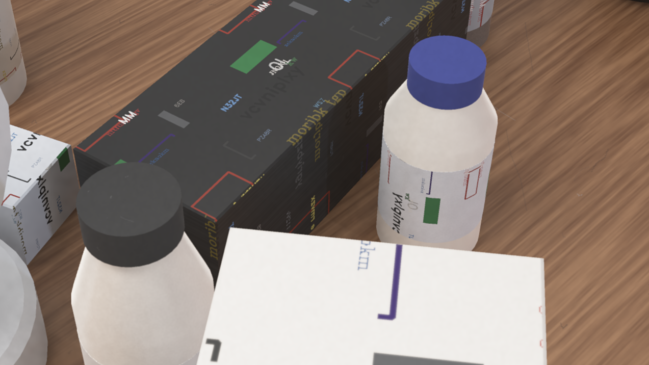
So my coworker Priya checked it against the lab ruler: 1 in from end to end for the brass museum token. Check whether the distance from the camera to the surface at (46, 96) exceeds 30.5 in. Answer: No
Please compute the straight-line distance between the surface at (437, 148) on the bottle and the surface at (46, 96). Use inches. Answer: They're about 8.8 in apart.
